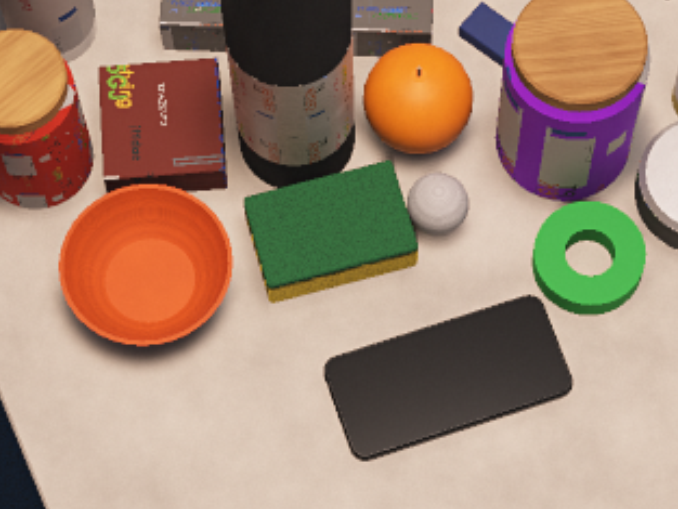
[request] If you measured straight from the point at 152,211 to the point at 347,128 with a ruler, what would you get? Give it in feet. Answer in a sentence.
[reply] The distance from the point at 152,211 to the point at 347,128 is 0.4 feet.
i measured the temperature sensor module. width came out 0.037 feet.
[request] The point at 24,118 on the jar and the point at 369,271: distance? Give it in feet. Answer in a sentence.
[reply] The segment joining the point at 24,118 on the jar and the point at 369,271 has a length of 0.8 feet.
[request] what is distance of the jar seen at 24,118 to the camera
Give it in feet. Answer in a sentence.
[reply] The jar seen at 24,118 is at a depth of 4.4 feet.
